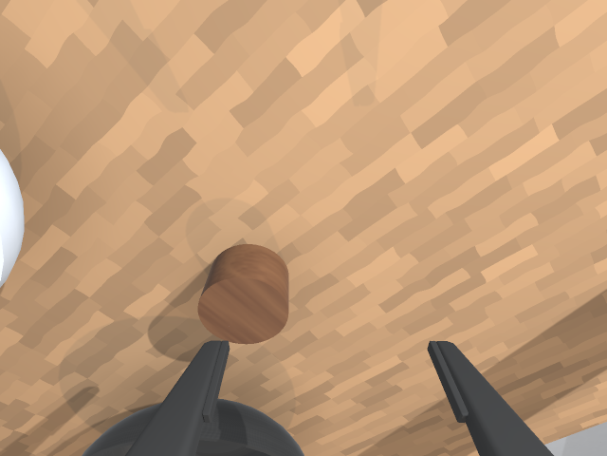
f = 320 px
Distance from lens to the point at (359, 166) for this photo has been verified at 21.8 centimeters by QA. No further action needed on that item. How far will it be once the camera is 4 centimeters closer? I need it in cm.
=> That comes to 17.8 centimeters.
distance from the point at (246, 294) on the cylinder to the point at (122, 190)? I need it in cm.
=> 11.3 centimeters
